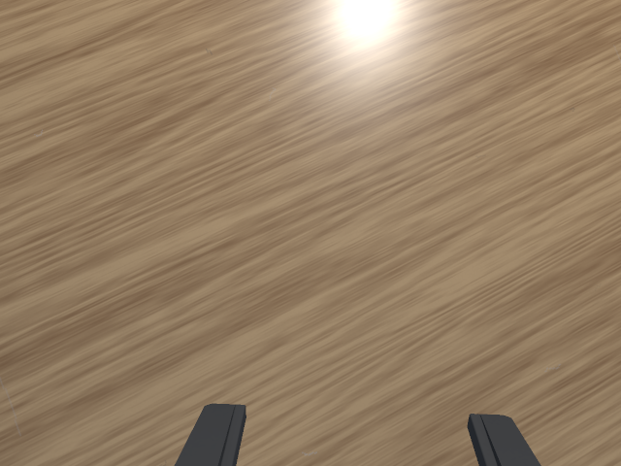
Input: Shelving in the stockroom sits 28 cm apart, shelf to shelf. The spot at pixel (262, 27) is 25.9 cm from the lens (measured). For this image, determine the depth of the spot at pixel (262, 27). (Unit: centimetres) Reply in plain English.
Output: Using the given value, 25.9 cm.
